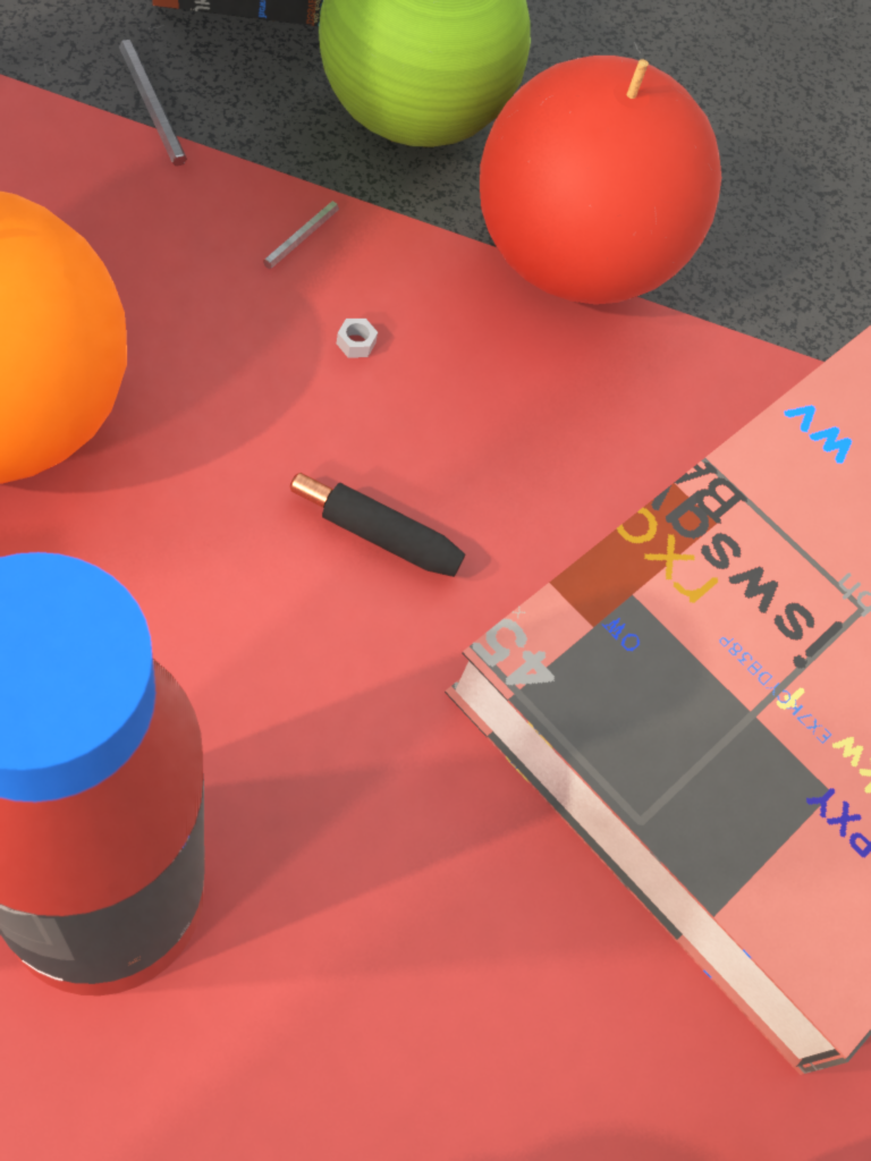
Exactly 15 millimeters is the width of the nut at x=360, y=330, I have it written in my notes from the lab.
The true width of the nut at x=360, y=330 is 15 millimeters.
